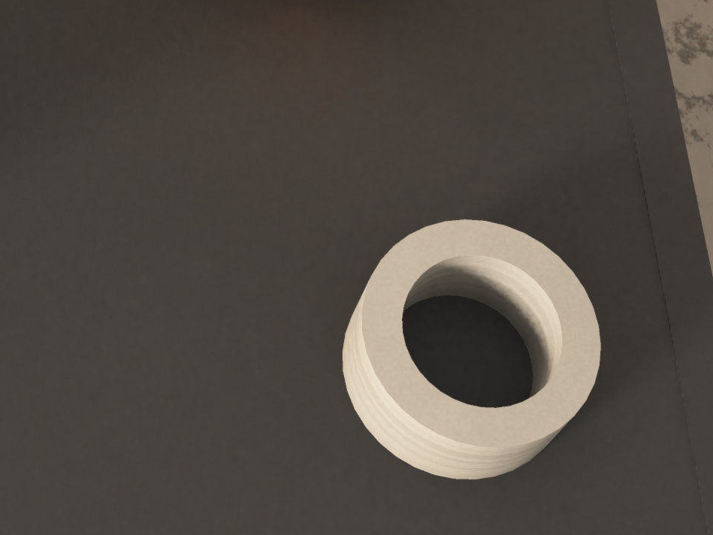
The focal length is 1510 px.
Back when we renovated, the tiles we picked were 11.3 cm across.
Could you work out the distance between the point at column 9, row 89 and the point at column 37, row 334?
Roughly 5.5 cm in a straight line.

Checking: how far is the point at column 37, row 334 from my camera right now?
About 29.1 cm.

